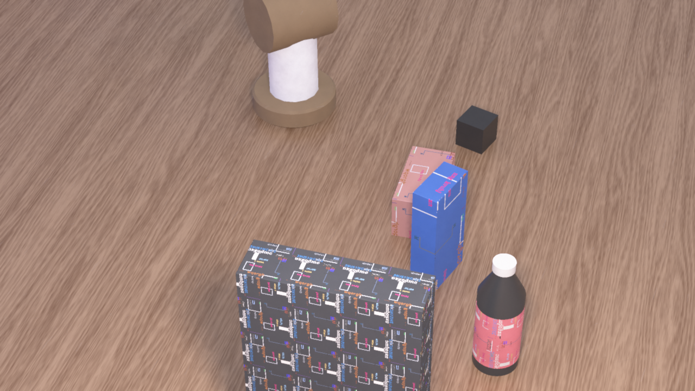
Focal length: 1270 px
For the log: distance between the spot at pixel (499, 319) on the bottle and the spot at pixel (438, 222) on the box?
around 0.18 metres
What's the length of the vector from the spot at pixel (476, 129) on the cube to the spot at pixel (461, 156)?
around 0.05 metres
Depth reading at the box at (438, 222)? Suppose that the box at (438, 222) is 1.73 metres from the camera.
1.73 metres
